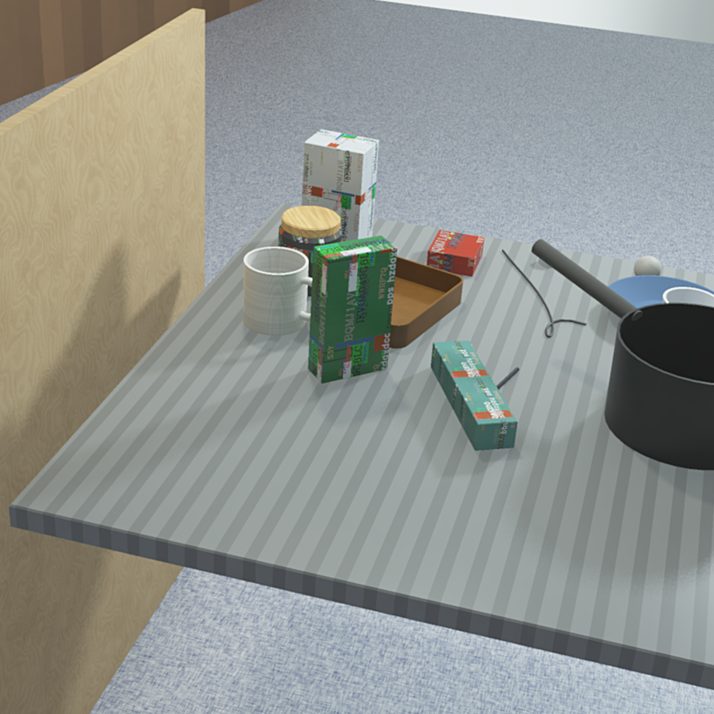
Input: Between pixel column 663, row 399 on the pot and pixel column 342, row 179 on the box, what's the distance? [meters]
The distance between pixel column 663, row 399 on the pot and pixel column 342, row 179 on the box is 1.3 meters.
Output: 1.3 meters
